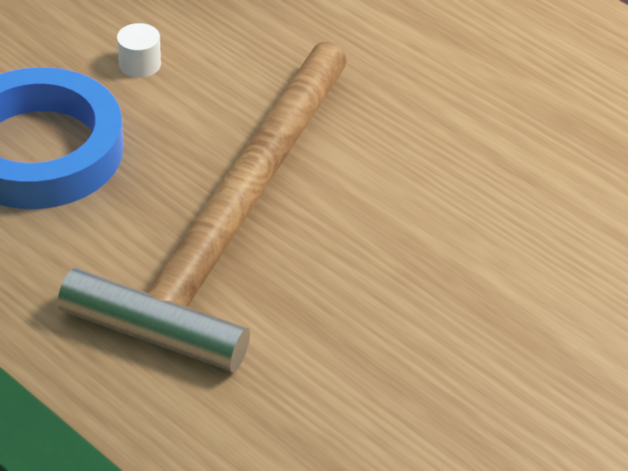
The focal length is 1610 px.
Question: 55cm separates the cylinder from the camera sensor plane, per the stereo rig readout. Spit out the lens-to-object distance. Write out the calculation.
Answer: Distance from the camera: about 55.0 cm (from the question)
So the depth is 55.0 cm.
